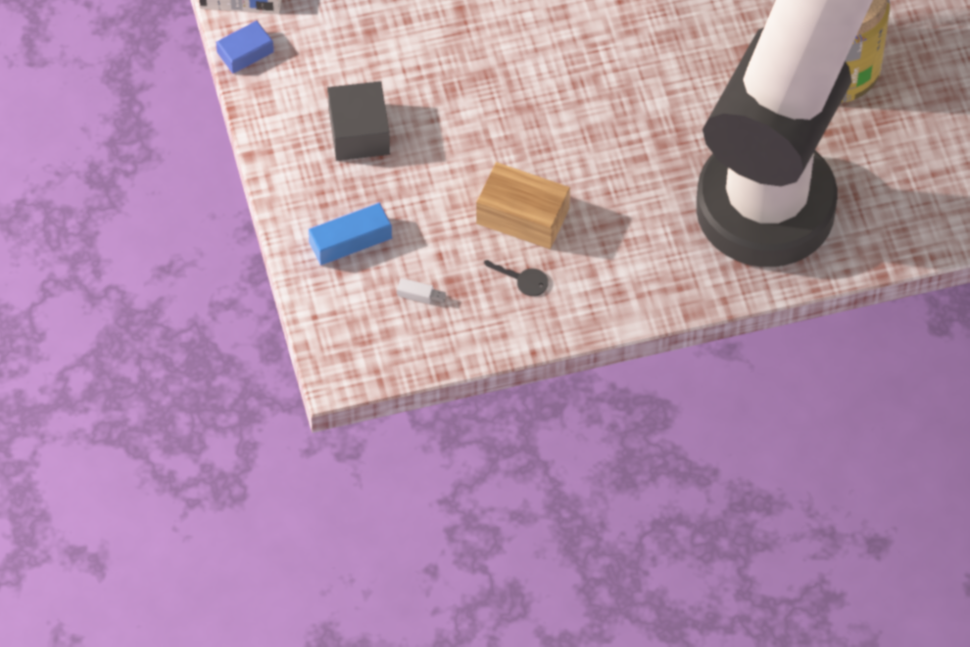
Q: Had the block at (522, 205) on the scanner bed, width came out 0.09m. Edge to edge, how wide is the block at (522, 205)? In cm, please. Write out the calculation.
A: True size = 9.0 cm, as given
So the width is 9.0 cm.
